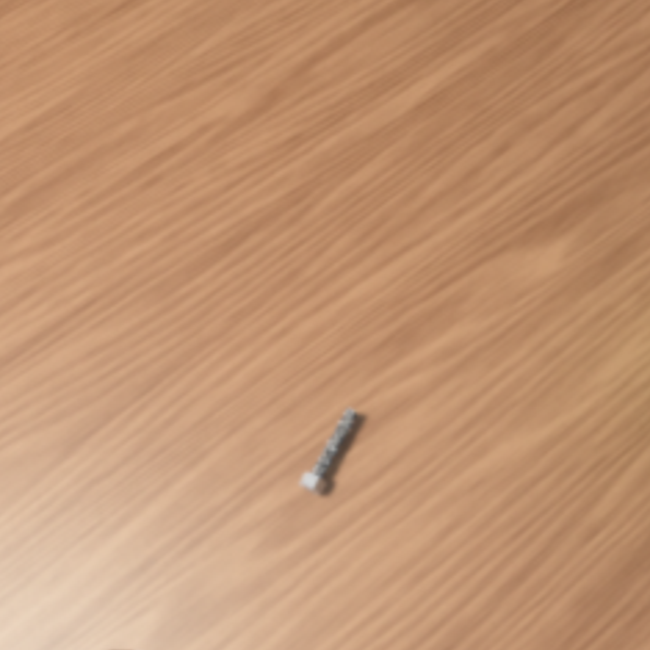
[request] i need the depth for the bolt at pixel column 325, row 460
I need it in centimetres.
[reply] Its depth is about 19.7 centimetres.
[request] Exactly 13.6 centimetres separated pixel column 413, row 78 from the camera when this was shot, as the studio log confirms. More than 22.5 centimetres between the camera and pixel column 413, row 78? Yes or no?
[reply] No.
